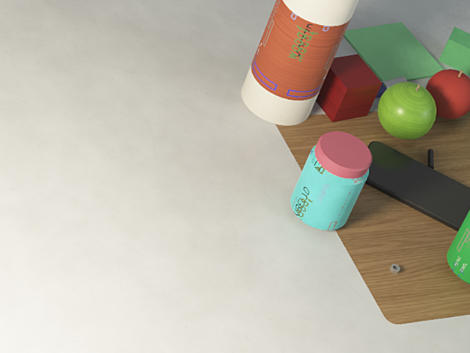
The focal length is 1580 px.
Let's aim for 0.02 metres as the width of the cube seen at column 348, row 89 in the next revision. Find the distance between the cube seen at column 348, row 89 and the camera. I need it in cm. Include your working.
Physical size ≈ 6.6 cm
Endpoints: (325, 79), (373, 100)
Size in the image = √((373 - 325)² + (100 - 79)²) = 52 px
Depth = focal length × physical size / size in the image = 1580 × 6.6 / 52 = 200.5 cm
